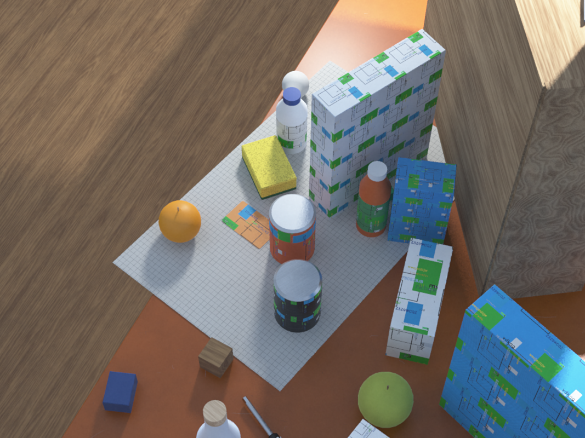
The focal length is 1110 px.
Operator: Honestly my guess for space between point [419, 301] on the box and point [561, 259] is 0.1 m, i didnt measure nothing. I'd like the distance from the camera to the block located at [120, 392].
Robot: 1.67 m
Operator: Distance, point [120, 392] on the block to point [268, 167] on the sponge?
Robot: 0.46 m
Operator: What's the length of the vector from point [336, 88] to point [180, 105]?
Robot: 1.38 m
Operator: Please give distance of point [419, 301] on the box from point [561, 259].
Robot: 0.23 m
